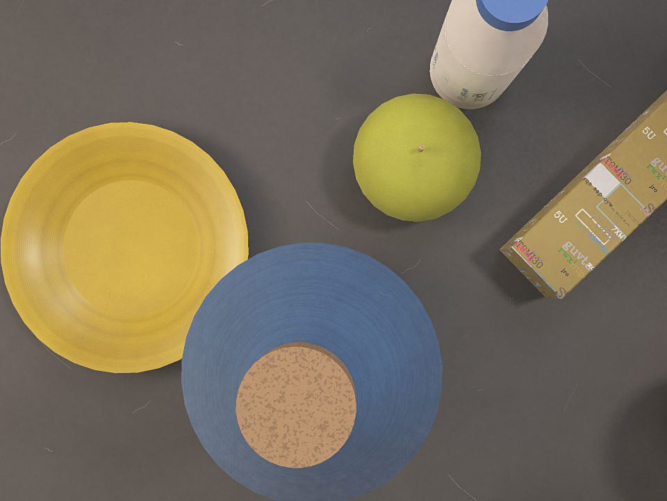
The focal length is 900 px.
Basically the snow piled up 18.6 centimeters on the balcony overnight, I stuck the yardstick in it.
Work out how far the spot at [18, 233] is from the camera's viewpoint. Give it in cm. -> 52.4 centimeters.
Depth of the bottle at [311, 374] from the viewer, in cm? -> 22.4 centimeters.
